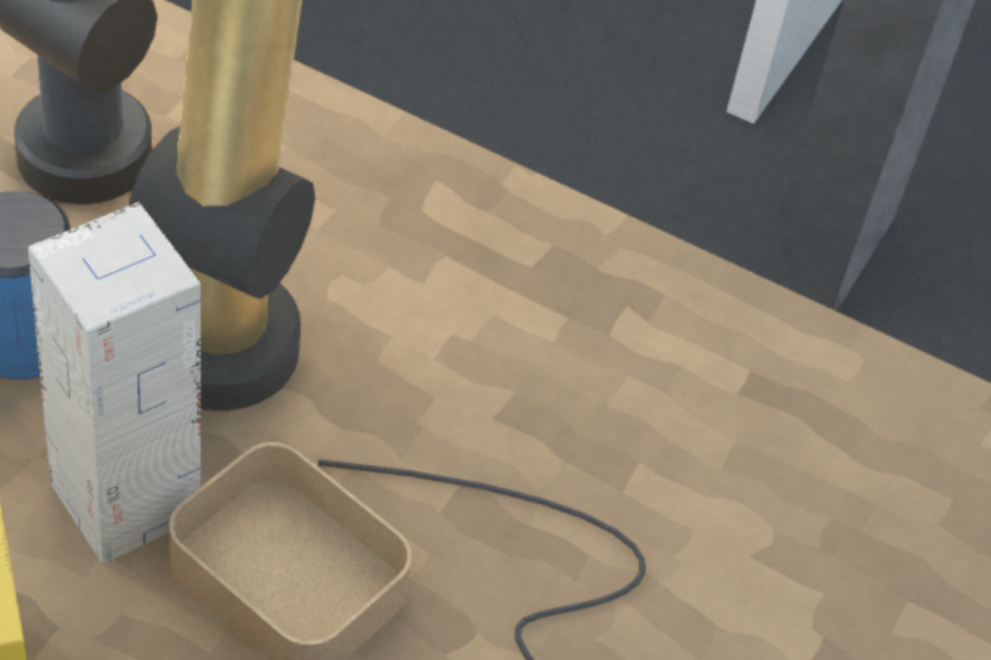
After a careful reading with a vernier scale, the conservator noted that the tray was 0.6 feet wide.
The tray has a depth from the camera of 5.4 feet.
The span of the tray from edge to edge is 0.6 feet.
